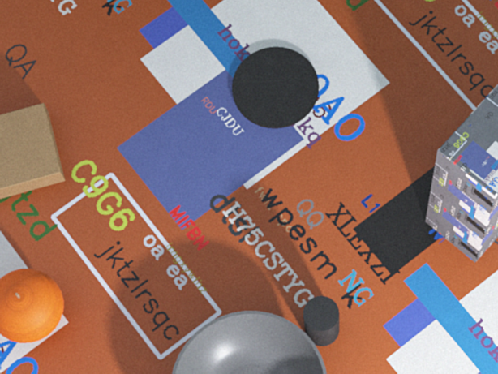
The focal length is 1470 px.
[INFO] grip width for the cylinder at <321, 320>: 3cm
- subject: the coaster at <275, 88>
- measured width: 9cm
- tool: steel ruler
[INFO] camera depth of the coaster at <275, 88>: 154cm
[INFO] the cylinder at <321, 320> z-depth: 139cm
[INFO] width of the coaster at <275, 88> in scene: 9cm
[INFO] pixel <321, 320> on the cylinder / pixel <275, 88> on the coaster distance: 27cm
